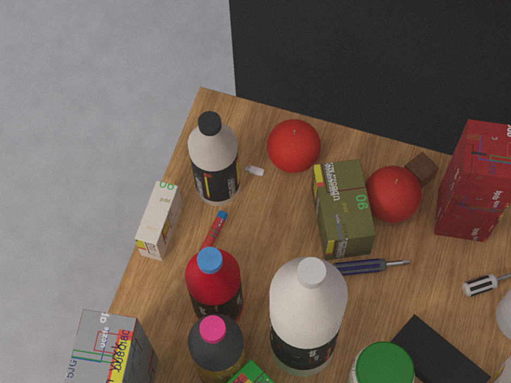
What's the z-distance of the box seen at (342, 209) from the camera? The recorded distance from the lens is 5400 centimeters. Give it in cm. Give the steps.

5400 centimeters can't be right, so I'll go by the picture.
True span ~ 13.5 cm
Edges: (334, 162), (351, 256)
Apparent span = sqrt((351 - 334)**2 + (256 - 162)**2) = 96 px
Focal length ~ 850 px
Depth = focal length * true span / apparent span = 850 * 13.5 / 96 = 119.5 cm
